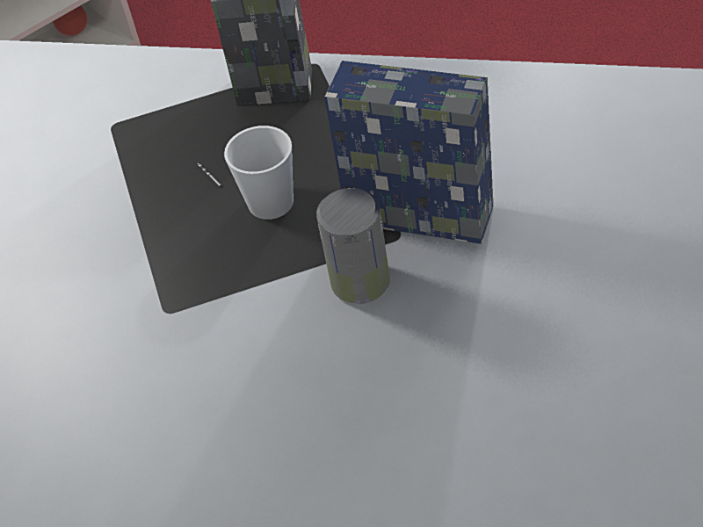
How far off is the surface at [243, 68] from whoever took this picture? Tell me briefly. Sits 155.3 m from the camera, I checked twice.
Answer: I think there's been a mix-up: it looks like 155.3 cm, not 155.3 m.
